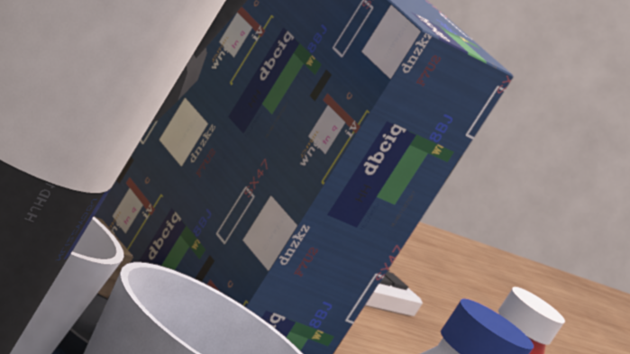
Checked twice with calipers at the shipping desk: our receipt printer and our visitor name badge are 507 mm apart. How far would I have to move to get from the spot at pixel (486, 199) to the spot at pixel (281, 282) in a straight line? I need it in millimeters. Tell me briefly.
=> 2504 millimetres
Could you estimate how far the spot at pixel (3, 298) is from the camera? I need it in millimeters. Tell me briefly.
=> Around 766 millimetres.
